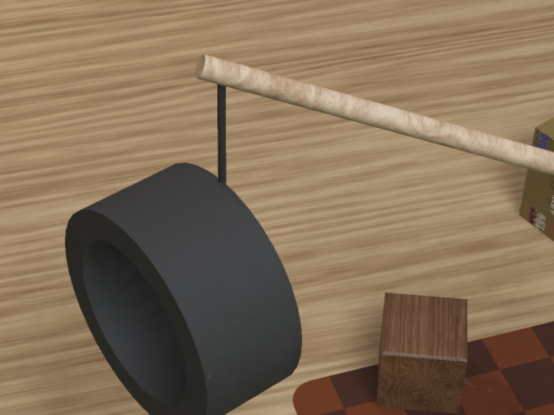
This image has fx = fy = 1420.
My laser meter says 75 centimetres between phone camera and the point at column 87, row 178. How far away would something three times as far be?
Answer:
225 centimetres
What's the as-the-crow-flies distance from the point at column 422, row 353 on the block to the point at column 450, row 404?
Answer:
~3.4 centimetres
